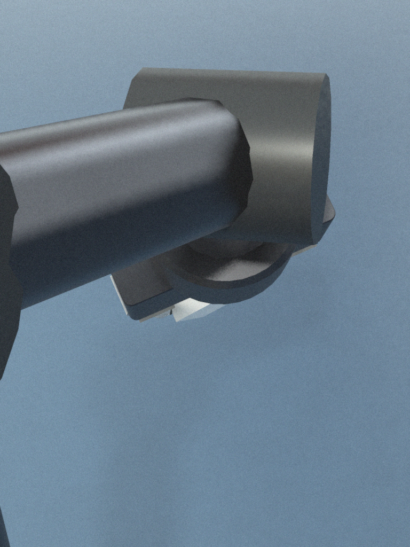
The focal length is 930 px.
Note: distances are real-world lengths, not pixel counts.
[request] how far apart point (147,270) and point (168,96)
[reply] The distance is about 145 mm.
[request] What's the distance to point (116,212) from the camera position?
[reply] Roughly 253 mm.
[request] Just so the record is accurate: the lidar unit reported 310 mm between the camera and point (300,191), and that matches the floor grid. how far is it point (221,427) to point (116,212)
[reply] I get 705 mm.
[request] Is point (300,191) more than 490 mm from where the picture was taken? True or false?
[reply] False
